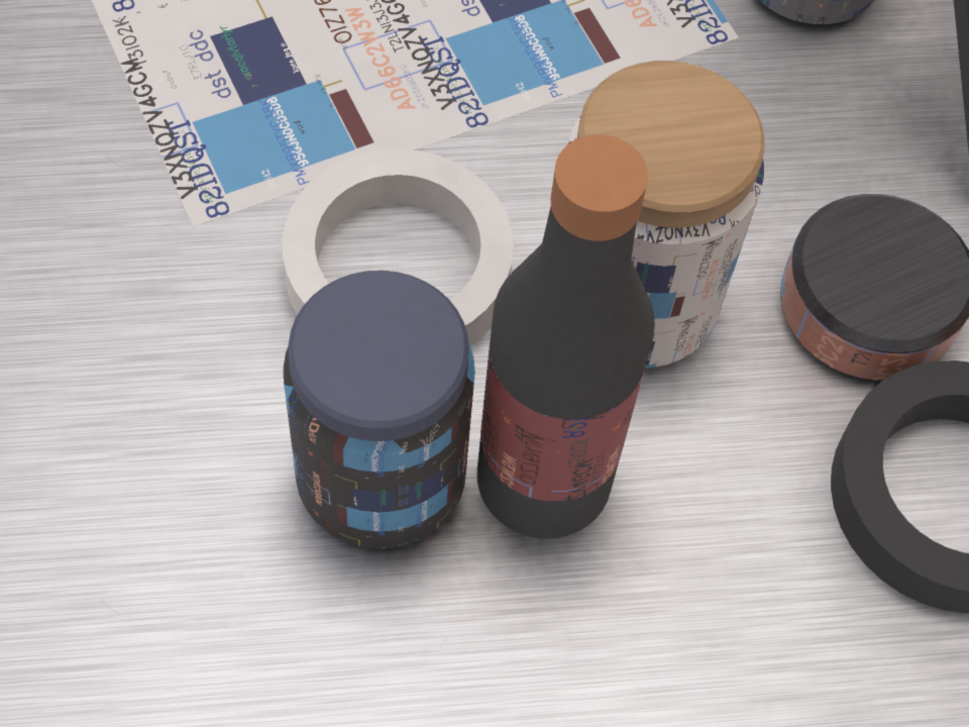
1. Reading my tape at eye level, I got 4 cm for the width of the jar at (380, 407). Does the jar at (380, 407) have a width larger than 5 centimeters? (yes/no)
no
